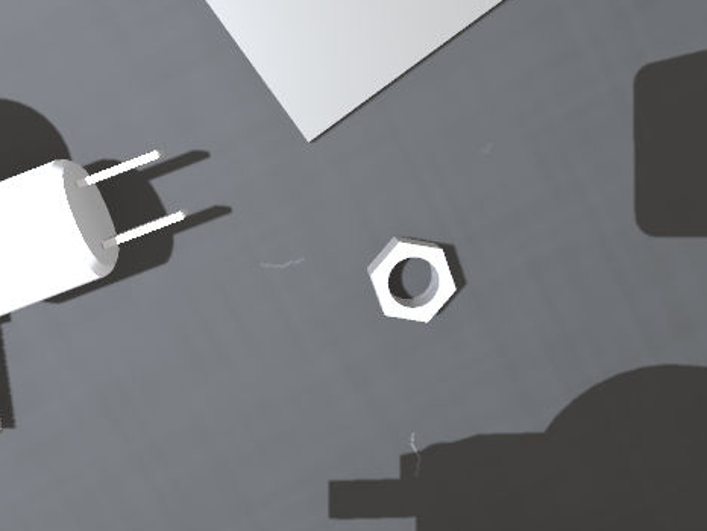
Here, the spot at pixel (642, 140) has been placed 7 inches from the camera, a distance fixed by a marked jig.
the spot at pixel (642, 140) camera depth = 7 inches.
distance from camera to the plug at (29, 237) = 6 inches.
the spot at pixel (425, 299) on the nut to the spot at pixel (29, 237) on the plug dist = 3 inches.
